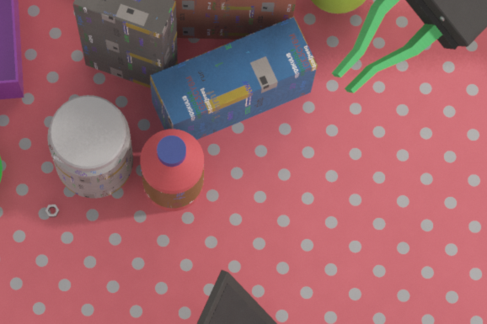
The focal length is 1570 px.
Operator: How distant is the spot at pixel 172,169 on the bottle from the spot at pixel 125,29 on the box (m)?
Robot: 0.15 meters
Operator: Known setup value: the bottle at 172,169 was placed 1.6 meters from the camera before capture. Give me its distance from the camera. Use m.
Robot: 1.6 meters
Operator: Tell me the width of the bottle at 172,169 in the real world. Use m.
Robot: 0.06 meters
